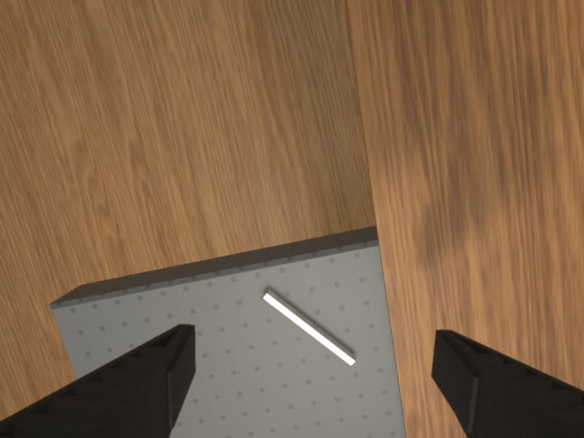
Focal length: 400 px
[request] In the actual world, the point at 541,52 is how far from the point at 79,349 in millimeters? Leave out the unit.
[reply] 215
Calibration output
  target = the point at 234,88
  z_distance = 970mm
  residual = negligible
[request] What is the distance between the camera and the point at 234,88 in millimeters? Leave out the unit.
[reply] 970
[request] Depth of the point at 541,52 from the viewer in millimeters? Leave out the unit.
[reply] 131
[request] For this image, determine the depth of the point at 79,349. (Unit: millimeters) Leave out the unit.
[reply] 167
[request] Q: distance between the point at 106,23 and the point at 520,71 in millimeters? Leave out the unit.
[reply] 1063
